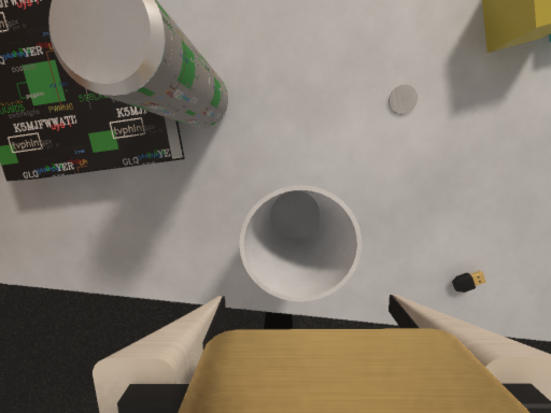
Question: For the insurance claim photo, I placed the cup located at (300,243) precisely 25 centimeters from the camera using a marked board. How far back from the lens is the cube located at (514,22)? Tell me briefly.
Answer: It's 19.6 centimeters away.

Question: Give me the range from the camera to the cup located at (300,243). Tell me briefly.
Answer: 25 centimeters, going by the figure you gave.

